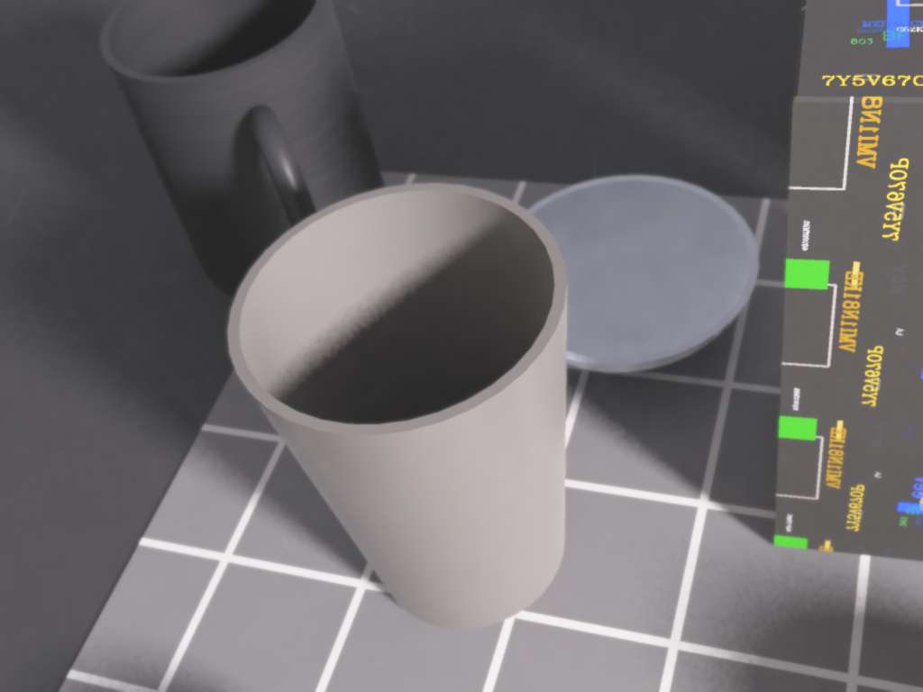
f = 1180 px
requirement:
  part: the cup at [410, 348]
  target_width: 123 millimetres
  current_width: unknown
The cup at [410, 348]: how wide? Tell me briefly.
The cup at [410, 348] measures 79 millimetres across.
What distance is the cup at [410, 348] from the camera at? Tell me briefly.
The camera depth at the cup at [410, 348] is 352 millimetres.
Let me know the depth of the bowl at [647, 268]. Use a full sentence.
Seen from the camera, the bowl at [647, 268] lies at a depth of 434 millimetres.
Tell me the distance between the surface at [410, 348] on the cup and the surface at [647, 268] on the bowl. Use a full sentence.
A string stretched from the surface at [410, 348] on the cup to the surface at [647, 268] on the bowl would measure 120 millimetres.
